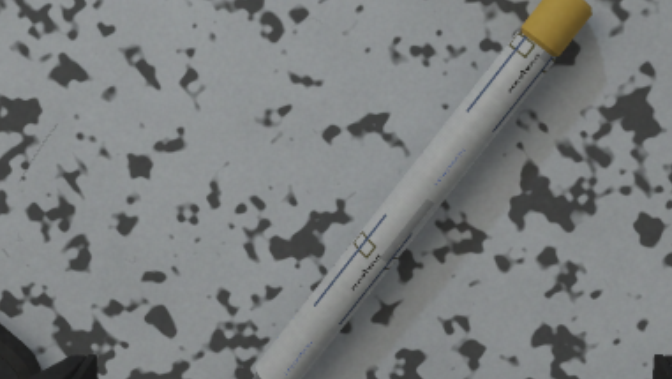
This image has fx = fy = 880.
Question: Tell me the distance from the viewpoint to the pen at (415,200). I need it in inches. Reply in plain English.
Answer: Roughly 7.4 inches.

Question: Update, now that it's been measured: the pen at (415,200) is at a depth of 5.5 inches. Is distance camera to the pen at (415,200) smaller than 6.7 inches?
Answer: yes

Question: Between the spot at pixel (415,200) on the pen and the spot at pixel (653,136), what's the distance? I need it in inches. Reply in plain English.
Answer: I get 1.6 inches.

